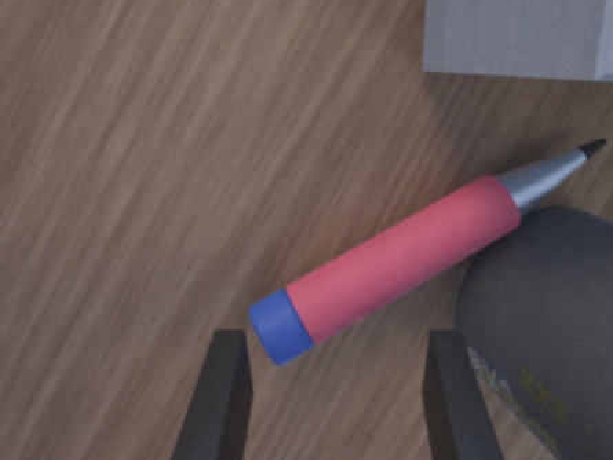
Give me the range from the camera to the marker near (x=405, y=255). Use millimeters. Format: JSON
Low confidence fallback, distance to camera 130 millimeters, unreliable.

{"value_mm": 133}

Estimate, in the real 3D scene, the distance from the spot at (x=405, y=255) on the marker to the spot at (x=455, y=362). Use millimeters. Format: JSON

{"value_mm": 35}

